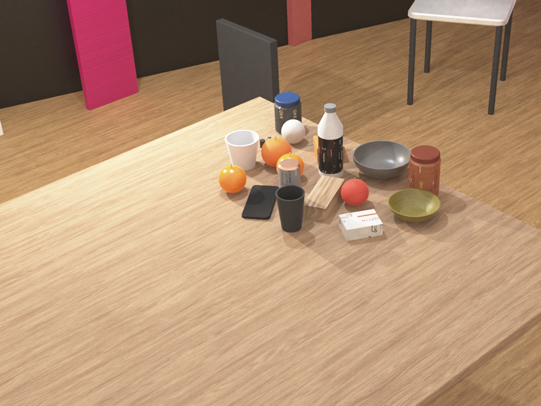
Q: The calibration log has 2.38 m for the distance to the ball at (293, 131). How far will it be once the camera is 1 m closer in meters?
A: 1.38
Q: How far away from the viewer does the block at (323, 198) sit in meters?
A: 2.12
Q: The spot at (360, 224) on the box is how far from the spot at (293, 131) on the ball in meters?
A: 0.47
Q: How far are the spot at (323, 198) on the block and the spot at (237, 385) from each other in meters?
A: 0.62
